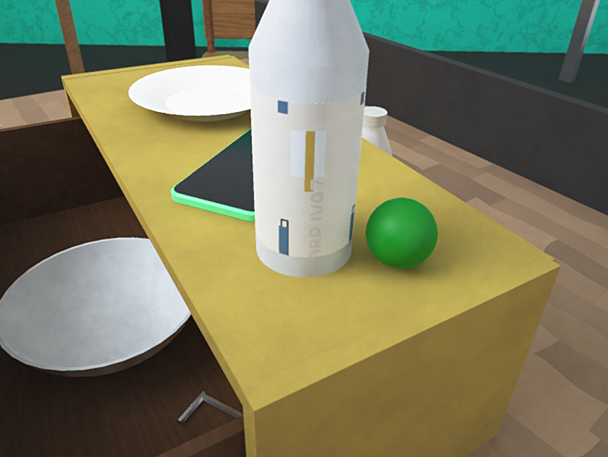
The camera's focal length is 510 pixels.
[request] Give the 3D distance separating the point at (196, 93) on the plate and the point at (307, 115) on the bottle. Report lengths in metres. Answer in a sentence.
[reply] My estimate is 0.339 m.
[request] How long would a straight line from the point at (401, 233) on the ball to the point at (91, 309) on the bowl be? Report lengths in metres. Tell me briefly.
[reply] Straight line: 0.345 m.
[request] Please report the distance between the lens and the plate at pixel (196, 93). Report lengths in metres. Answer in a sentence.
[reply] I'd say 0.549 m.
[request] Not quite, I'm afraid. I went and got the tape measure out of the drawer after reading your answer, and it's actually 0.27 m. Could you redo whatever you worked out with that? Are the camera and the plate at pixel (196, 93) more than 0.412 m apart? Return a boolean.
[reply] False
